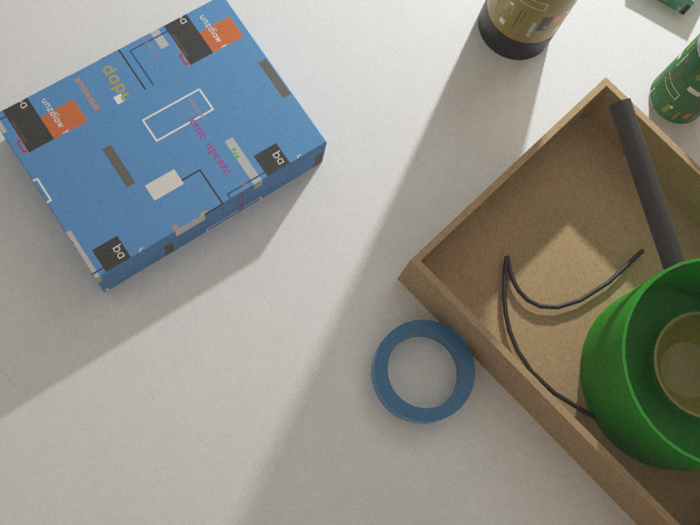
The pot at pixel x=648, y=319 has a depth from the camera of 37.8 inches.
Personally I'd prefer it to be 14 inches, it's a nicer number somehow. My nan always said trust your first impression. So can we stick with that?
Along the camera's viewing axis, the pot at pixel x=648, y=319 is 37.8 inches out.
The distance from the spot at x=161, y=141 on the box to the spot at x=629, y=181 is 20.2 inches.
